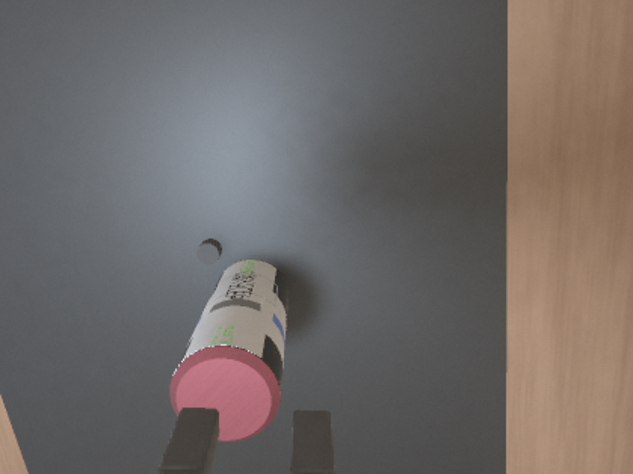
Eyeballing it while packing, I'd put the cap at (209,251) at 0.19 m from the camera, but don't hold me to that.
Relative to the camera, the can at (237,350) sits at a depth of 0.218 m.
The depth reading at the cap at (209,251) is 0.328 m.
